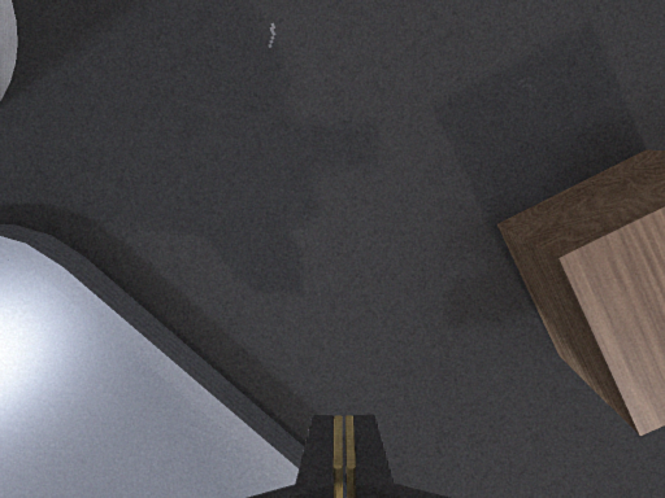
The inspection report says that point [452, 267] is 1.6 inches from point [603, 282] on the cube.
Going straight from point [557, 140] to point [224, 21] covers 3.1 inches.
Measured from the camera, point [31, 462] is 5.3 inches away.
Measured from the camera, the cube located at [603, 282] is 3.5 inches away.
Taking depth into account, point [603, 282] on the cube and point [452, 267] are 1.6 inches apart.
